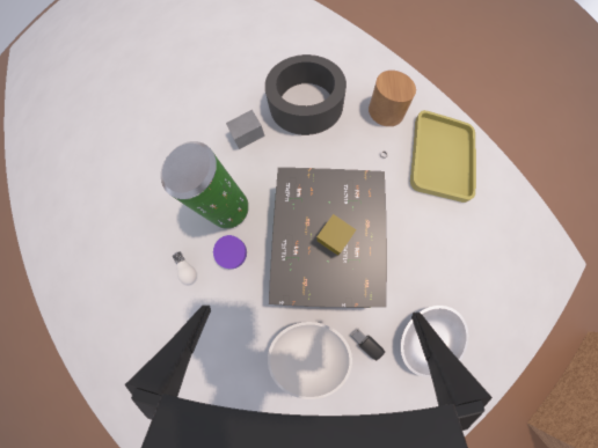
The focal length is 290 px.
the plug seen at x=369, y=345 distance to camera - 29.7 cm
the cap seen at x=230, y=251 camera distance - 33 cm
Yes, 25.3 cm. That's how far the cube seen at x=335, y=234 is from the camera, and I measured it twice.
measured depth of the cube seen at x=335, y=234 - 25.3 cm
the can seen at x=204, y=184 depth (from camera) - 22 cm
